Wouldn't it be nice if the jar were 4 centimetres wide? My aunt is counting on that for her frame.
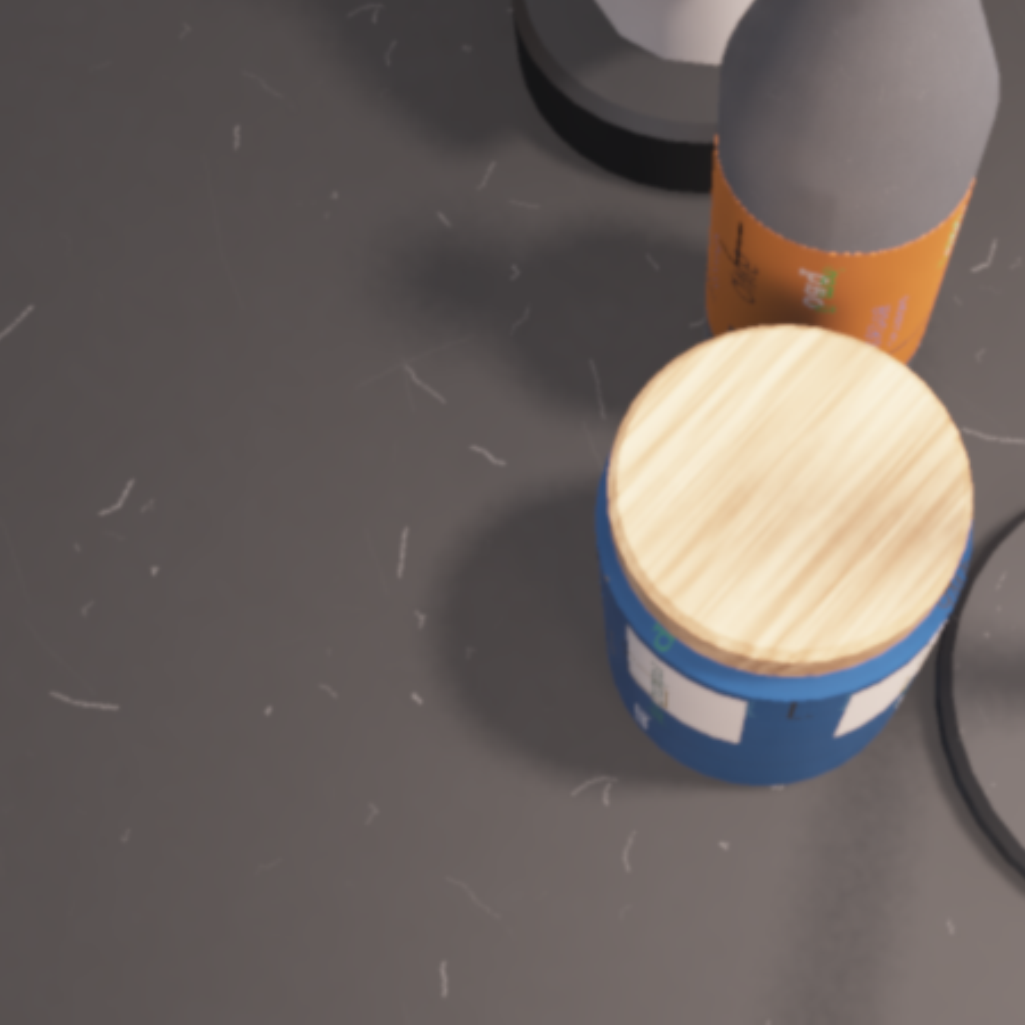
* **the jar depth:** 32 centimetres
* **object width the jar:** 8 centimetres
